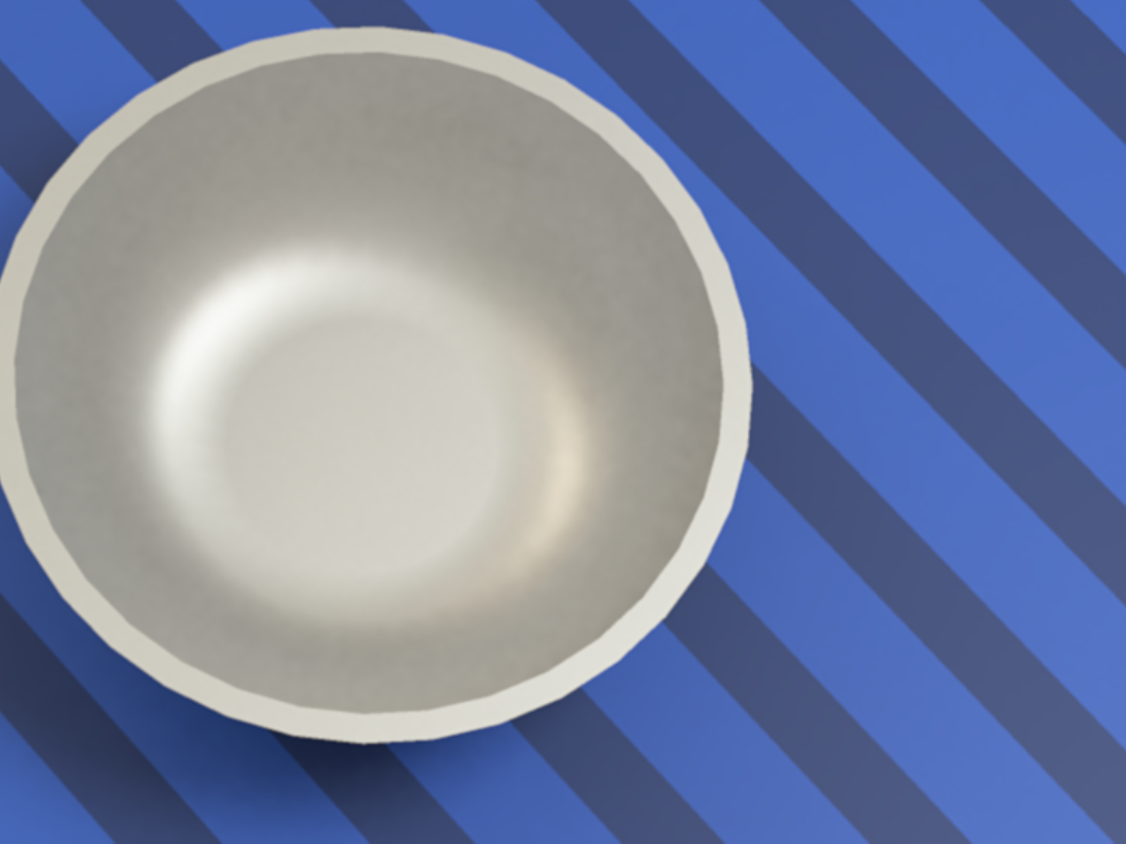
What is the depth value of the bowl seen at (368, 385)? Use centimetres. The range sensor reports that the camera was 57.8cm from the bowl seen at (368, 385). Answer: 57.8
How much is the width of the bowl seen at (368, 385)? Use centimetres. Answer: 10.7
